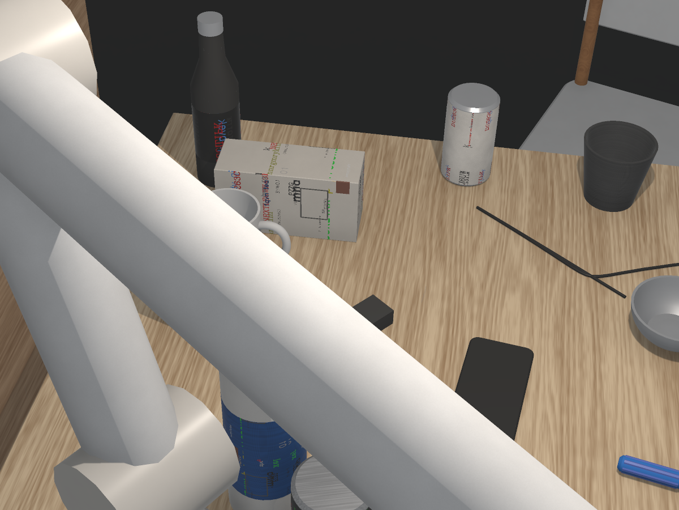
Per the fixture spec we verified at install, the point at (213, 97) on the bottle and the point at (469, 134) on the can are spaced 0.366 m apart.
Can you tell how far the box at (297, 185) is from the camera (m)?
1.48 m.
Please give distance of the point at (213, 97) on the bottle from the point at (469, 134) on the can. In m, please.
0.366 m.
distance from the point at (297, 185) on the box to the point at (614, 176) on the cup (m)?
0.445 m.
